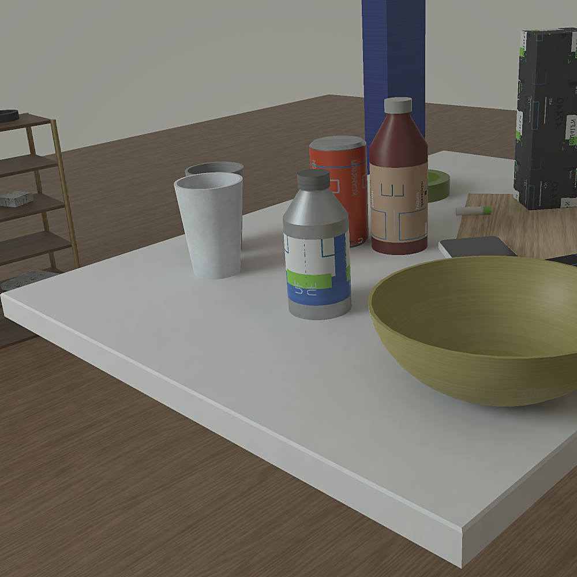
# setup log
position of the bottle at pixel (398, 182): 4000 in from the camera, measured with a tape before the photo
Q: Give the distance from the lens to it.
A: 4000 in can't be right. It looks like about 34.6 in.
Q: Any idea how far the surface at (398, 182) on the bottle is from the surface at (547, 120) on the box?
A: Around 9.8 in
